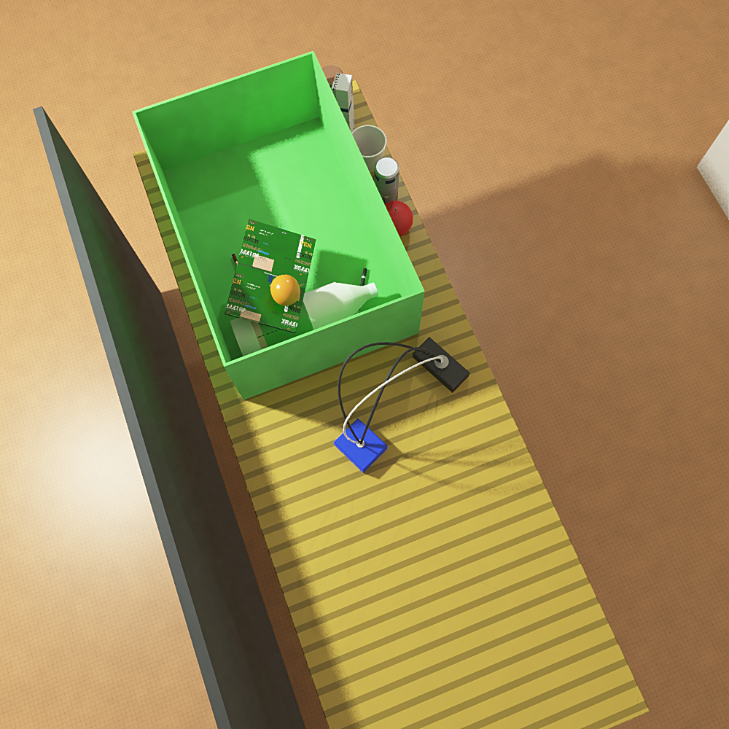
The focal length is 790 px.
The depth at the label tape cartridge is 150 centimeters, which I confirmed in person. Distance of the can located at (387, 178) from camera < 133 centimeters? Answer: no
